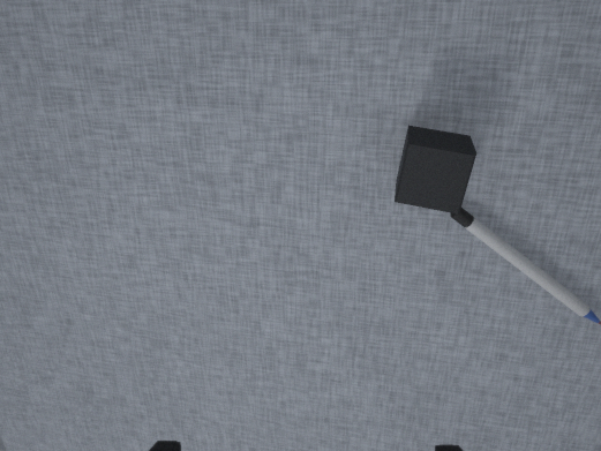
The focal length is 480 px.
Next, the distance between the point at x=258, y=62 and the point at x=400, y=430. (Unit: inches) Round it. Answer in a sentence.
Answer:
They're about 12 in apart.
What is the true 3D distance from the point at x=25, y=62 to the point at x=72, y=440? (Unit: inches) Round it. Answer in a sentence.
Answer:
I get 15 in.
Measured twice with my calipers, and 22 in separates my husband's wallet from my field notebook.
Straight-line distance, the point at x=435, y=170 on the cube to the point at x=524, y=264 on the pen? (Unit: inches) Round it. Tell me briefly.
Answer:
Approximately 4 in.
